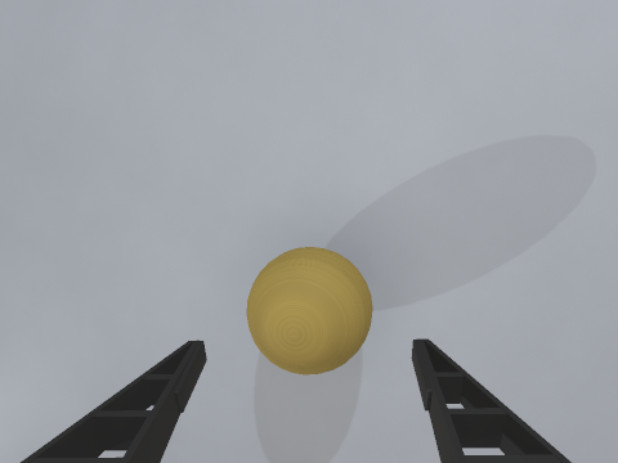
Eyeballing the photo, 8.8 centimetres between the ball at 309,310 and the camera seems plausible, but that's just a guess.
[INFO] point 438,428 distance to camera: 9 centimetres
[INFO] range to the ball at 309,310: 14.9 centimetres
